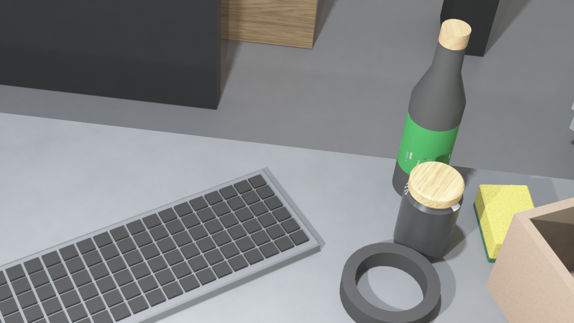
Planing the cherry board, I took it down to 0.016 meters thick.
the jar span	0.1 meters.
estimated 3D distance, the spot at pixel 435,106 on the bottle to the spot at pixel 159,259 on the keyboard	0.33 meters.
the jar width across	0.06 meters.
